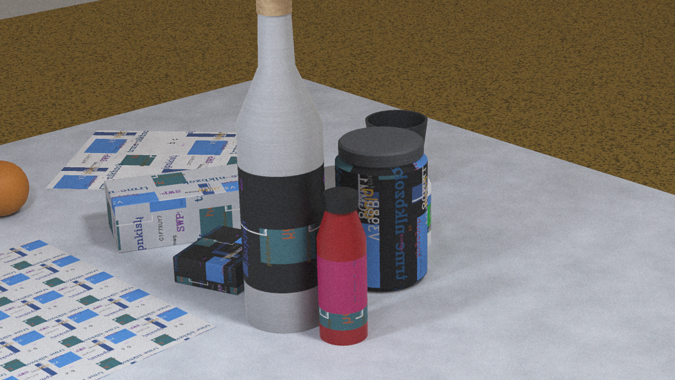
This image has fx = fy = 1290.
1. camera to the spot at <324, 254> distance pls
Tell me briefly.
About 1103 millimetres.
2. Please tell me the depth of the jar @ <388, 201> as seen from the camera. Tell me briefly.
1188 millimetres from the camera.
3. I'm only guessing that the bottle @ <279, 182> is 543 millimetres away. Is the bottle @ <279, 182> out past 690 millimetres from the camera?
Yes.
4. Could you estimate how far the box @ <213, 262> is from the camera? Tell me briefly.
1232 millimetres.
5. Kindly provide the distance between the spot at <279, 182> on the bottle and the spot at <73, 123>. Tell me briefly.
Around 3601 millimetres.
